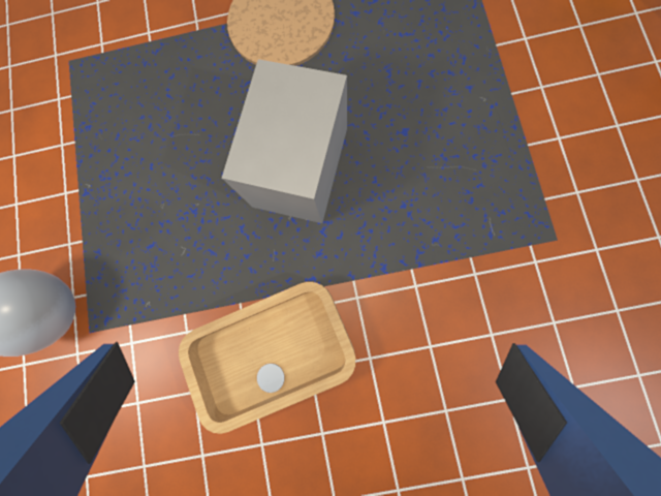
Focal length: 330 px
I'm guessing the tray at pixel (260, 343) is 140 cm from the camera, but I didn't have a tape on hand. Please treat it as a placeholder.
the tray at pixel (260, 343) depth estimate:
26.9 cm.
